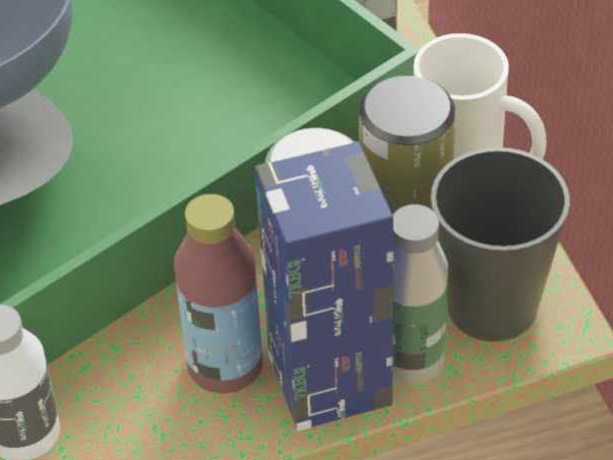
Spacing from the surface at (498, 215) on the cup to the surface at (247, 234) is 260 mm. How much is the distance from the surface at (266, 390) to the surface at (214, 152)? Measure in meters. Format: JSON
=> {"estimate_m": 0.31}
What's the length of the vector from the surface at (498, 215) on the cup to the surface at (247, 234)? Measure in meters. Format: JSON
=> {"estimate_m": 0.26}
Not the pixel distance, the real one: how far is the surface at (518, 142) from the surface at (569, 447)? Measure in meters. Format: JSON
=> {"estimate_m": 0.51}
